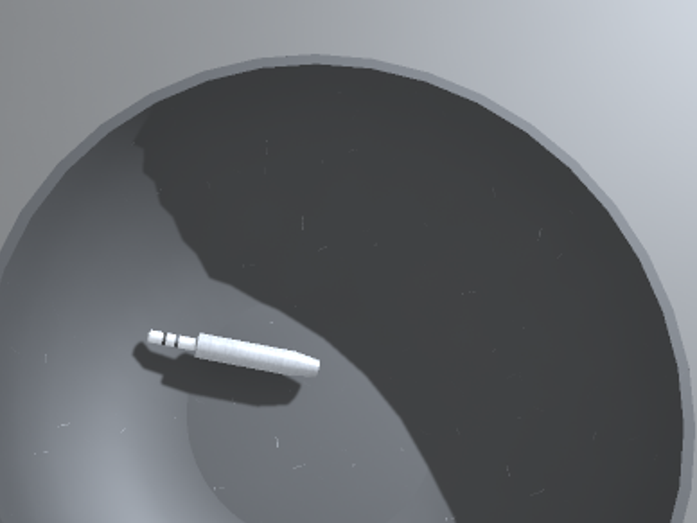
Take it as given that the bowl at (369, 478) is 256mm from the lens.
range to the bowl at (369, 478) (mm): 256
